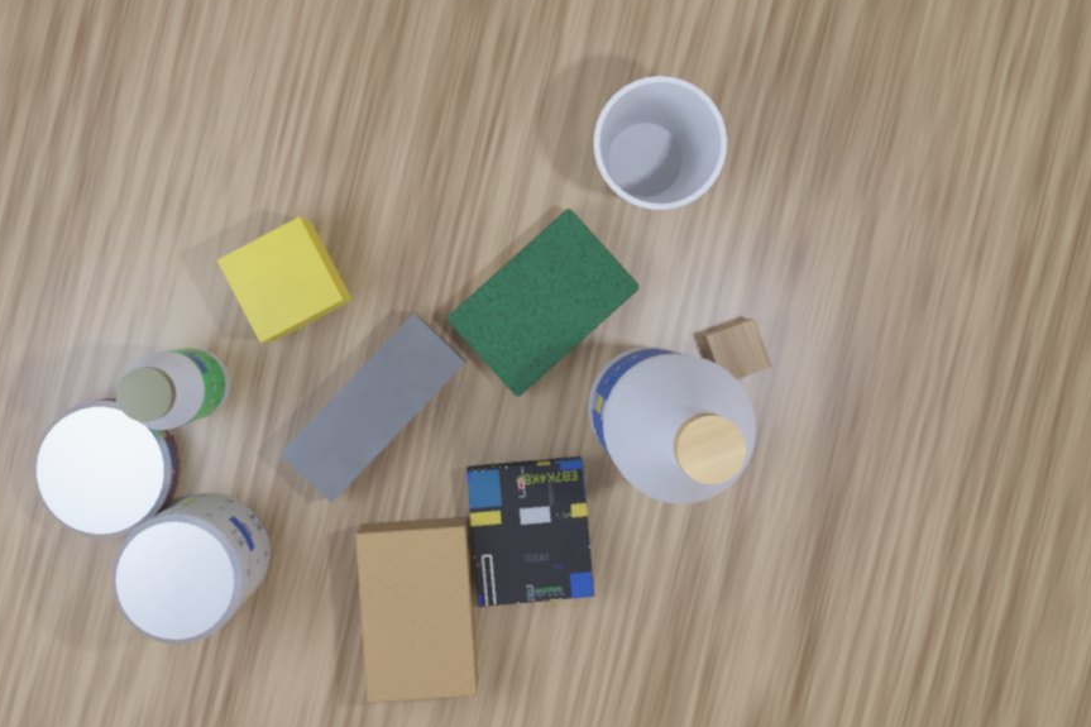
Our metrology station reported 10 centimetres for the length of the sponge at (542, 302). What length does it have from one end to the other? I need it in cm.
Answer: 10 cm
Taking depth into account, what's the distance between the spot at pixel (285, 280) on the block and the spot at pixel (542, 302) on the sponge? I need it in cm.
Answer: About 15.5 cm
